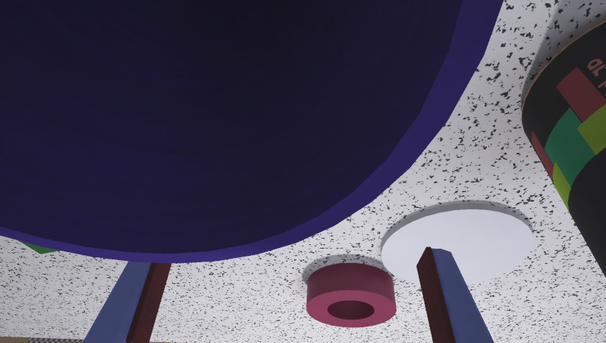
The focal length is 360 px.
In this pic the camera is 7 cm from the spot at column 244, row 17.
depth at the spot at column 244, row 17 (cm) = 7
